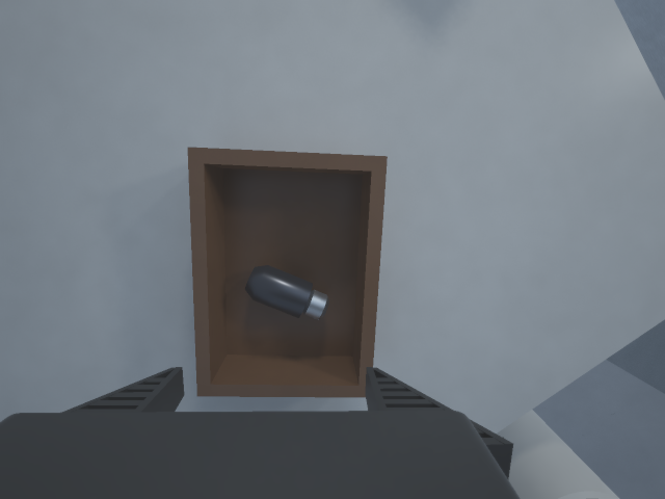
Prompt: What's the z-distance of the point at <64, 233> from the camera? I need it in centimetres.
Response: 20.4 centimetres

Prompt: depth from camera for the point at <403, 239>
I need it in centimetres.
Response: 21.5 centimetres

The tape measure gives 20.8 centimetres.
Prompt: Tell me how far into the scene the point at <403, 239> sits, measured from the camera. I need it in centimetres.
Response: 20.8 centimetres

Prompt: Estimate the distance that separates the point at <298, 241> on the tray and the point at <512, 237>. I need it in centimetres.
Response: 14 centimetres

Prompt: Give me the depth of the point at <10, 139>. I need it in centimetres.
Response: 18.7 centimetres

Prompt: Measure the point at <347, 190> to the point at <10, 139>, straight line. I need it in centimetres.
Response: 19.8 centimetres

